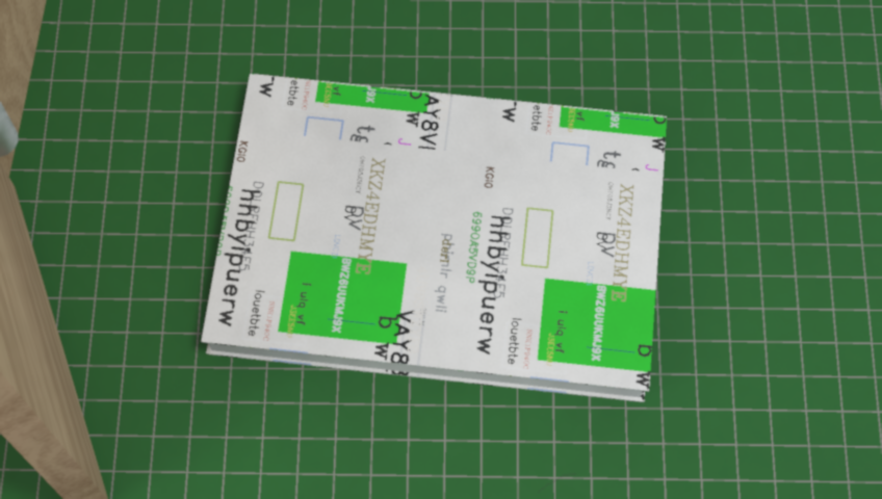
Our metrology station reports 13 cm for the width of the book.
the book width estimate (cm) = 13
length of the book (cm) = 18.8
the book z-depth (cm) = 67.2
